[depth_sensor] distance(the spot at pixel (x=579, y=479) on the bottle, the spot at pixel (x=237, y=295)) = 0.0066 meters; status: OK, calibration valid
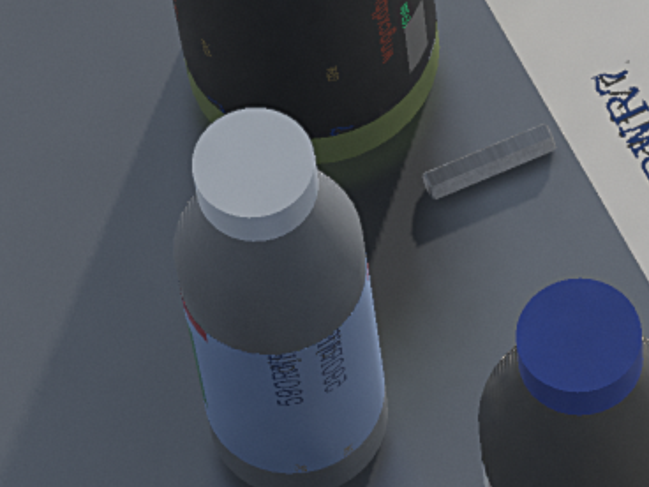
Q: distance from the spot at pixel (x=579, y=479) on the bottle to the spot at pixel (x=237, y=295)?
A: 0.0066 meters can't be right. It looks like about 0.1 meters.
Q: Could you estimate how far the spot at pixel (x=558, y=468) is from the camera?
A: Its depth is about 1.42 meters.
